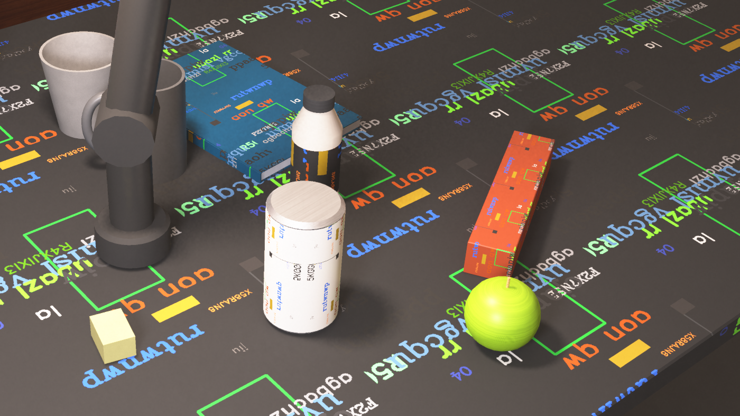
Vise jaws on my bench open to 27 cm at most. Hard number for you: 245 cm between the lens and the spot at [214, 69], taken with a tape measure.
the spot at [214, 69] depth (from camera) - 245 cm
